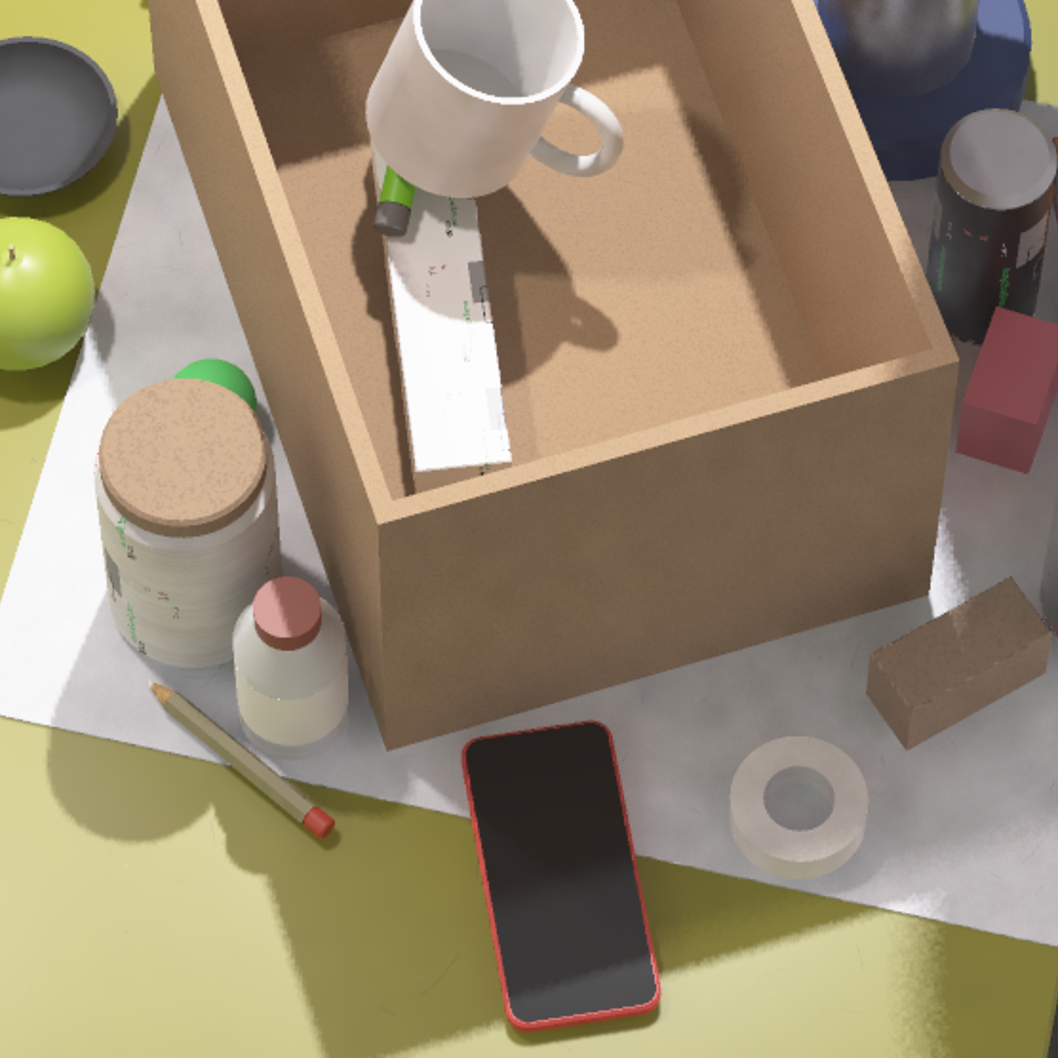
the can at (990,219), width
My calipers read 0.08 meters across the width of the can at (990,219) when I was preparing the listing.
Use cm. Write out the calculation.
Actual span ≈ 8.0 cm (from the question)
There's nothing to calculate: the width is 8.0 cm.
